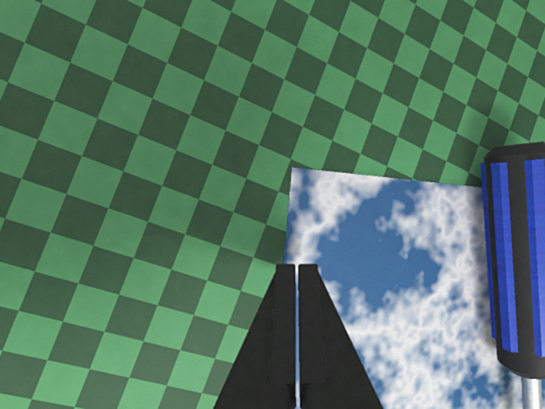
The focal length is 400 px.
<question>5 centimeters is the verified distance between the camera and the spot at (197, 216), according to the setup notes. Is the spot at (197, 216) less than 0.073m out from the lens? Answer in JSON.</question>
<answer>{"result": true}</answer>
